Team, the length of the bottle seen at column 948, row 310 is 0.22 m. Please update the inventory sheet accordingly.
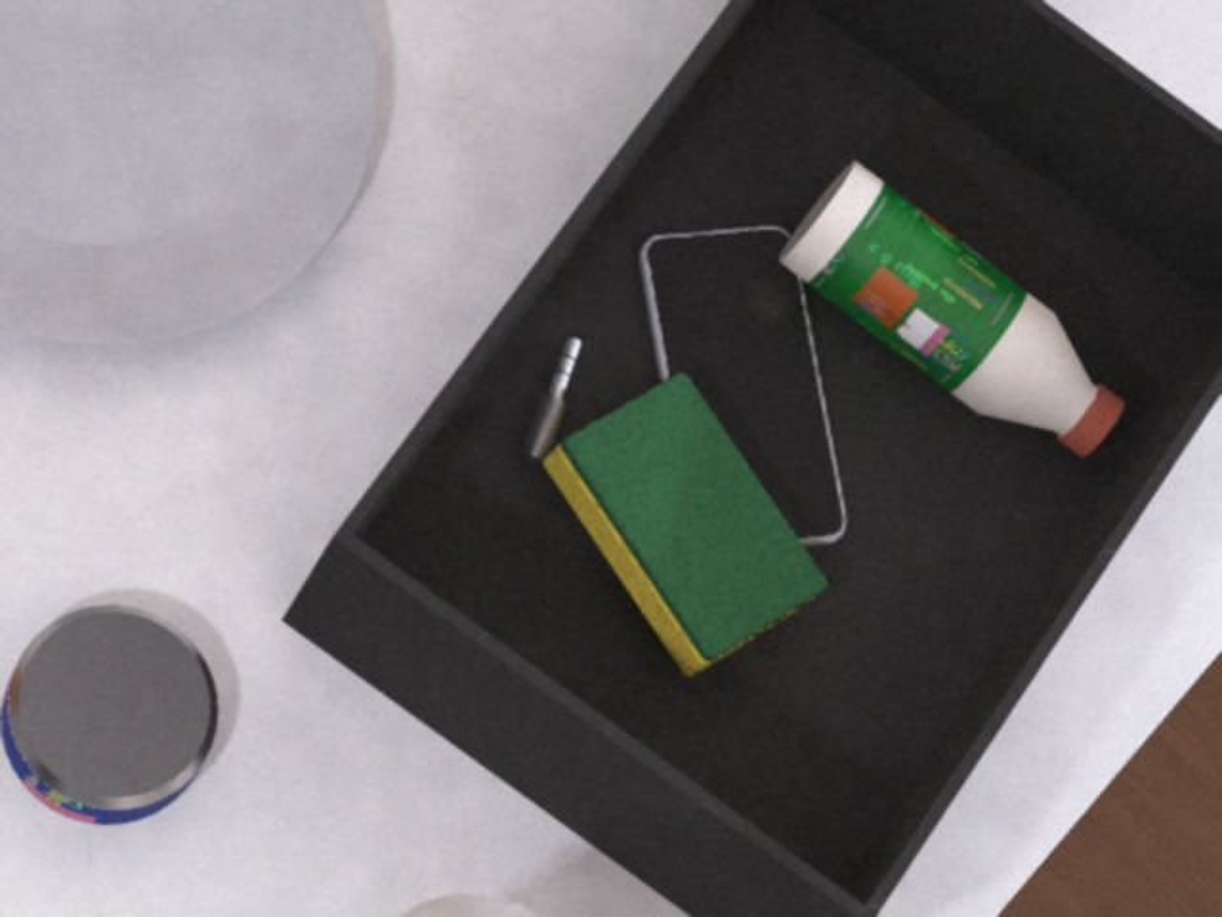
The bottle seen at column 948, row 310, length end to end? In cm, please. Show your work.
True size = 22.0 cm, as given
No estimate is needed, so the answer is 22.0 cm.
